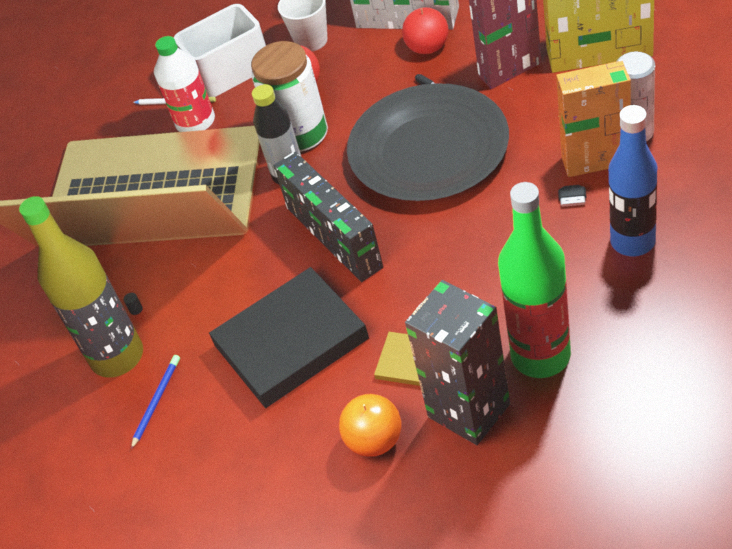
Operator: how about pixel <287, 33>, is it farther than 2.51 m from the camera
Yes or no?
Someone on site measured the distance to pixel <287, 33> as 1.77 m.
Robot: No.
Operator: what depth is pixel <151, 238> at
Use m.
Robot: Roughly 1.54 m.
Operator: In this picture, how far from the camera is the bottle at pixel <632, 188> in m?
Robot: Roughly 1.32 m.
